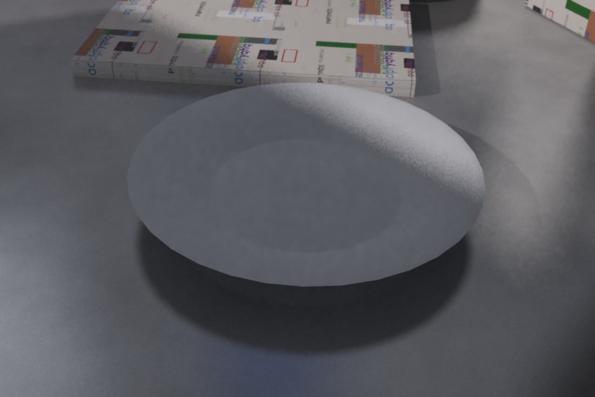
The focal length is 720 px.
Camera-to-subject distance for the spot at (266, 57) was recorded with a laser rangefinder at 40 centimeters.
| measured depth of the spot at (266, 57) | 40 centimeters |
